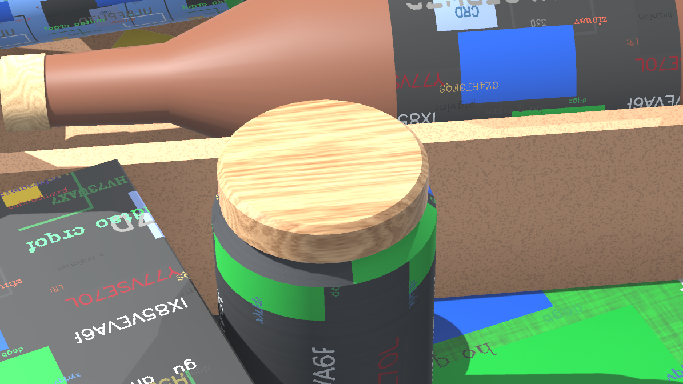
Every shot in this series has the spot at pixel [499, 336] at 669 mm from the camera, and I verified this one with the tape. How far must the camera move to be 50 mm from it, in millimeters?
619 mm.
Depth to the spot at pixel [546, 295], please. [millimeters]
686 mm.
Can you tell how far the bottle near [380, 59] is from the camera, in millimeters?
690 mm.
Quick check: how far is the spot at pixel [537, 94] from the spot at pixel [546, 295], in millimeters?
77 mm.
